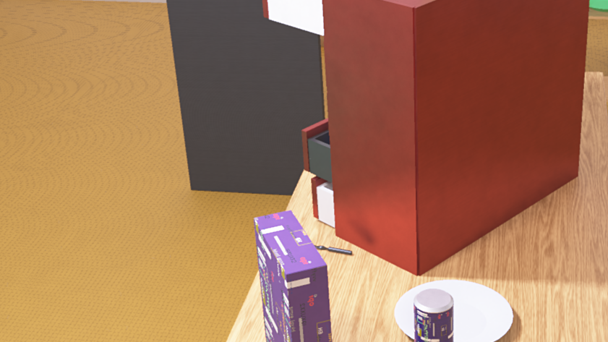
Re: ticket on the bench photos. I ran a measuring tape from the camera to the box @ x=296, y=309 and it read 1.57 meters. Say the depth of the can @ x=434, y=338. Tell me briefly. The camera is 1.64 meters from the can @ x=434, y=338.
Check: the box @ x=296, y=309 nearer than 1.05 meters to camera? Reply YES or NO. NO.
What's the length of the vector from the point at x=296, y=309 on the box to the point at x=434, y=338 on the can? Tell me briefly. I get 0.24 meters.
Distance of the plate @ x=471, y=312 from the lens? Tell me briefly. The camera is 1.87 meters from the plate @ x=471, y=312.
